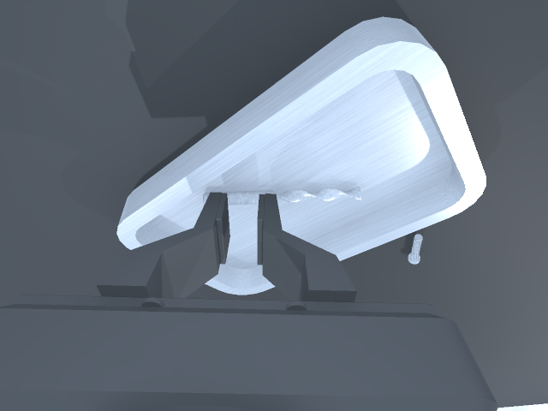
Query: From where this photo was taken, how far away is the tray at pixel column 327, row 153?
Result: It's about 117 millimetres away.
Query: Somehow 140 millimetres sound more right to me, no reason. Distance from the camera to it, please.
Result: The camera is 117 millimetres from the tray at pixel column 327, row 153.
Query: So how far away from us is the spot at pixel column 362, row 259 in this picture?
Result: Roughly 183 millimetres from the viewpoint.
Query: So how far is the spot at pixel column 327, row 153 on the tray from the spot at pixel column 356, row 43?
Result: They're about 42 millimetres apart.
